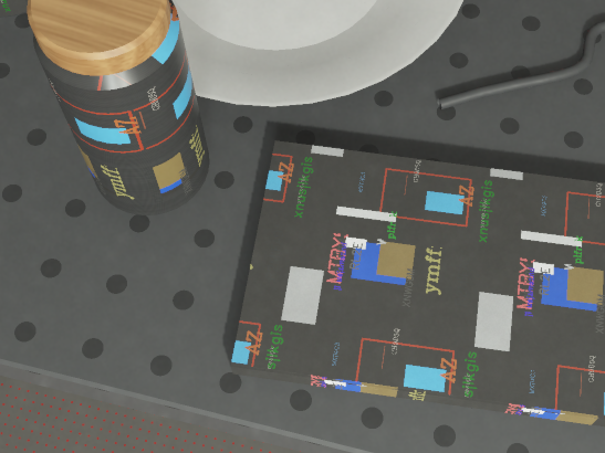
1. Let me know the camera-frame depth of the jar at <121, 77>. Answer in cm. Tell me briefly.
I'd estimate 41.5 centimeters.
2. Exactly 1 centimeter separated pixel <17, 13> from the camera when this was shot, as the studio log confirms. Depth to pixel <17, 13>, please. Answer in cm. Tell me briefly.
That 1 centimeter doesn't fit this picture. I'd estimate 57.9 centimeters.
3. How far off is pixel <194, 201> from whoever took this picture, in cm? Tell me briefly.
It's about 53.1 centimeters away.
